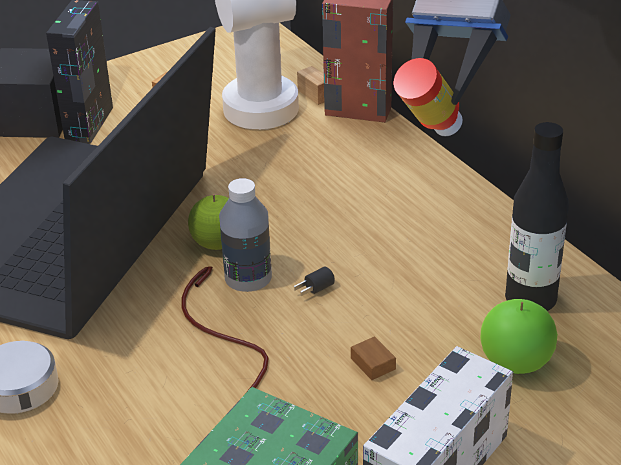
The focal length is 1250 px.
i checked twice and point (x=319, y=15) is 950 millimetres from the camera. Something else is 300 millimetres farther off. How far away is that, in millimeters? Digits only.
1250

